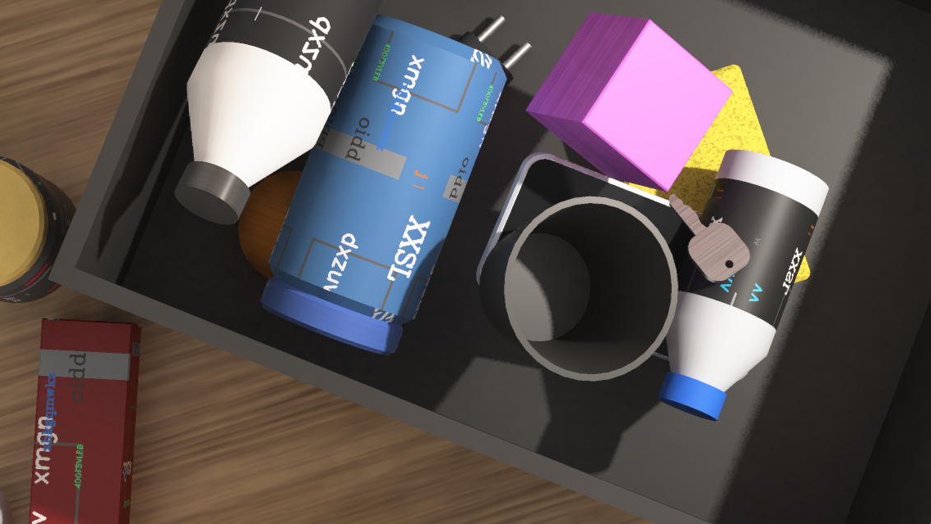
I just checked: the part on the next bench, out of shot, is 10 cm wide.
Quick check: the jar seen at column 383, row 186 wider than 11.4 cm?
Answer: Nope.
